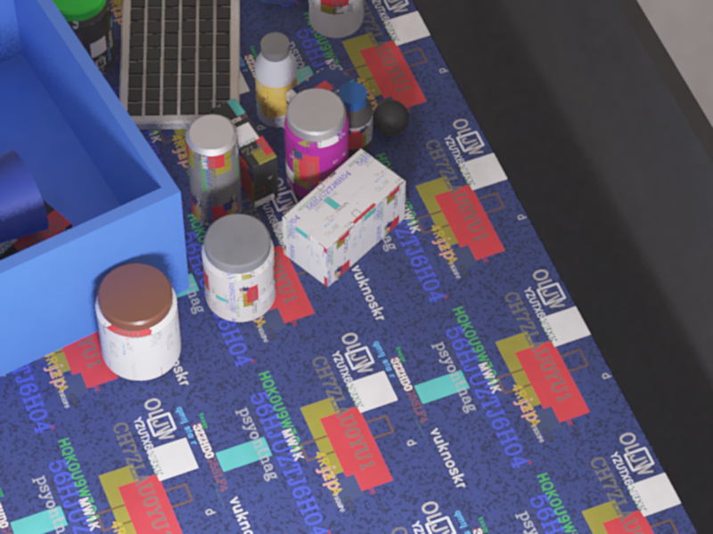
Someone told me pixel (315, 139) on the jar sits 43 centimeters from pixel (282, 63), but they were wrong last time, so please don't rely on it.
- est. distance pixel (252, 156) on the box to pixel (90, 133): 18 centimeters
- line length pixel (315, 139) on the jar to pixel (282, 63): 12 centimeters
